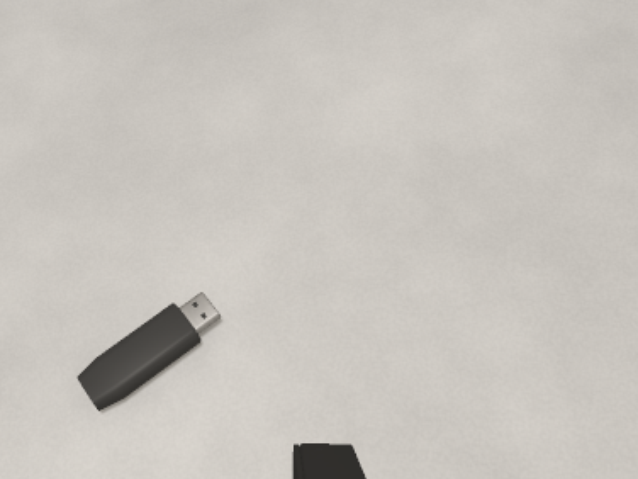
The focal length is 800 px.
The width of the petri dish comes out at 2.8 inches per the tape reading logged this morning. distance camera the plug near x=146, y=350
About 7.2 inches.
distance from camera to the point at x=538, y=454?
It's 6.9 inches away.
